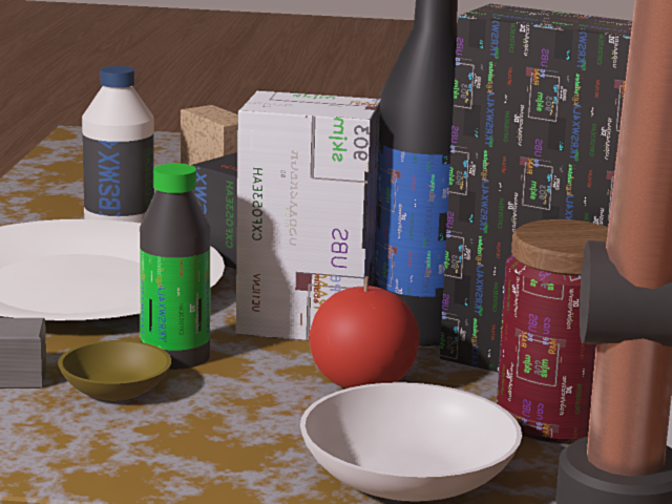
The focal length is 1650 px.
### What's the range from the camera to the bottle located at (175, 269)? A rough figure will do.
117 centimeters

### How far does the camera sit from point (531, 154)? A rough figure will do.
114 centimeters

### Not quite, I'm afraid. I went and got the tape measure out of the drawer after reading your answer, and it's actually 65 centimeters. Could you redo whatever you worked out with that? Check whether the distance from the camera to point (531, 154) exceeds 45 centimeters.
yes

